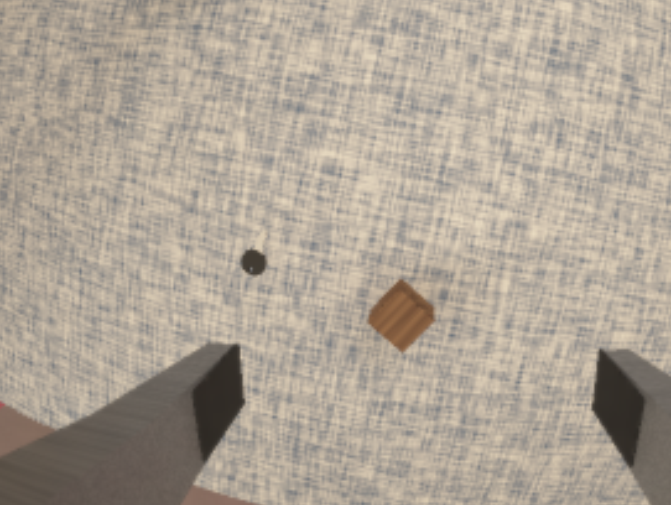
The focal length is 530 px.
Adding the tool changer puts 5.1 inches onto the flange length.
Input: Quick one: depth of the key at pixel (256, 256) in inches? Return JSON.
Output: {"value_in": 17.1}
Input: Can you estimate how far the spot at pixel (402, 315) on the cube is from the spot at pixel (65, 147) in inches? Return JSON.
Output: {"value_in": 13.3}
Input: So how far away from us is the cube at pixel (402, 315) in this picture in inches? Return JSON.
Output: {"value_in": 15.4}
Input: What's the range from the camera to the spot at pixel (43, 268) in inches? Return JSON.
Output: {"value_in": 18.8}
